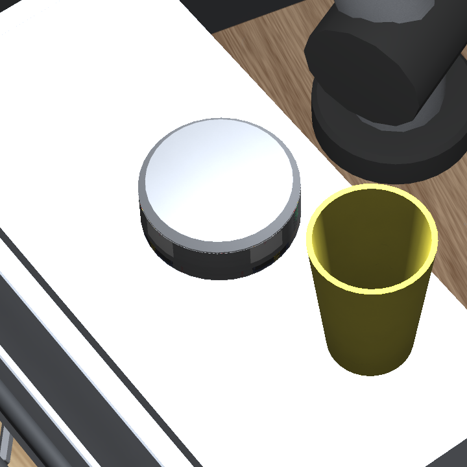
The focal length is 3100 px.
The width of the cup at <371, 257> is 0.06 meters.
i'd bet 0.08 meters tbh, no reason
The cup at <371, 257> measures 0.06 meters across.
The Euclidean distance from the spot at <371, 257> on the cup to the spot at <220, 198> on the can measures 0.09 meters.
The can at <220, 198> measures 0.08 meters across.
